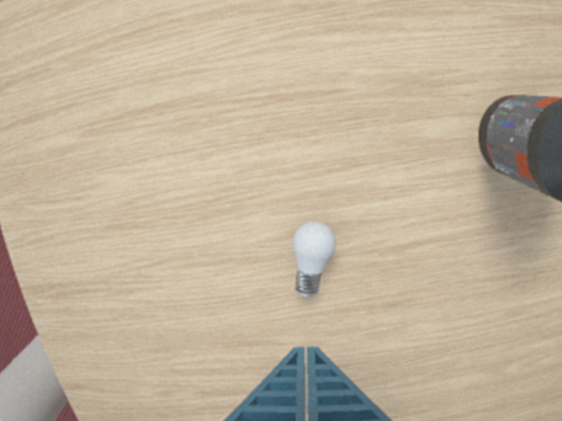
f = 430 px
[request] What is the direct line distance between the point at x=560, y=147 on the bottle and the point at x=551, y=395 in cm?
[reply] 28.1 cm.
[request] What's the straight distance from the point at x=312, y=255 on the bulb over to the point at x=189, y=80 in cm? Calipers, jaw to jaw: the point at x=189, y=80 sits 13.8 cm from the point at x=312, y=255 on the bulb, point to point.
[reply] 13.8 cm.
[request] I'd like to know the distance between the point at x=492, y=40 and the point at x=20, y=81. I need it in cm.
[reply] 33.9 cm.
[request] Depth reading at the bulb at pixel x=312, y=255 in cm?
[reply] 26.4 cm.
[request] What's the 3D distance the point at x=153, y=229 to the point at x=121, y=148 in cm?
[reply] 6.2 cm.
